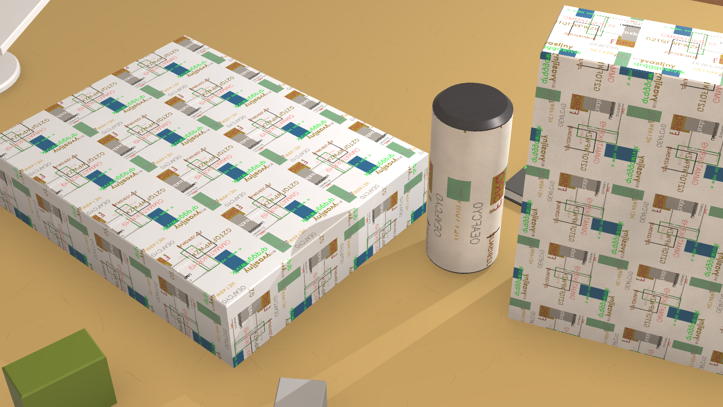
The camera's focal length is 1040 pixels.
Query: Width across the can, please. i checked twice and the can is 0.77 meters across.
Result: 0.77 meters can't be right. It looks like about 0.052 meters.
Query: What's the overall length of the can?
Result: 0.138 meters
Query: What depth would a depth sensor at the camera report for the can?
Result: 0.683 meters
